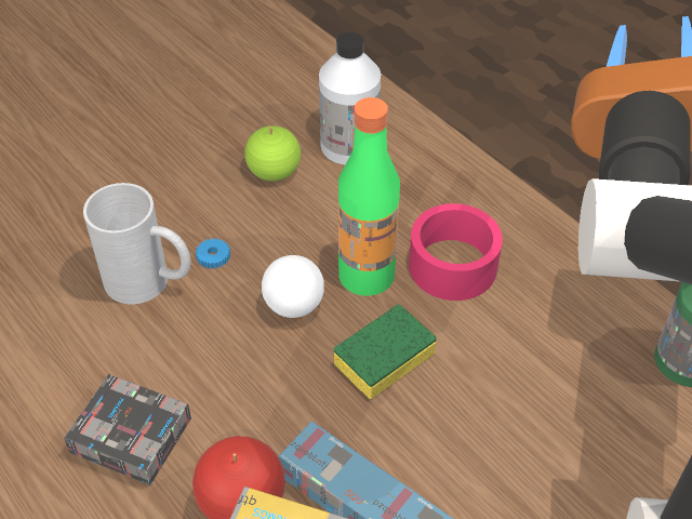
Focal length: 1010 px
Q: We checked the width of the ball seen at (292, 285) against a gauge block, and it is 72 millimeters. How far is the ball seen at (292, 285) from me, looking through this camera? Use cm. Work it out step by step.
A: Real size ≈ 7.2 cm (as stated)
Edge pixels: (270, 264), (314, 307)
Size in pixels = sqrt((314 - 270)^2 + (307 - 264)^2) = 62 px
Depth = focal length * real size / size in pixels = 1010 * 7.2 / 62 = 117.3 cm
